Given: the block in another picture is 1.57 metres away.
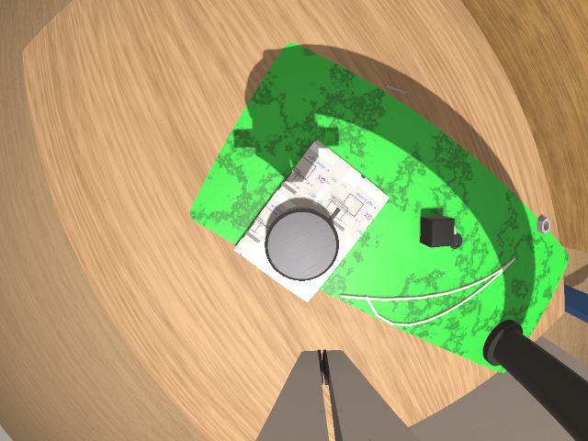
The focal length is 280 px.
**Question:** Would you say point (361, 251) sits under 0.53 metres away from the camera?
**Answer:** yes

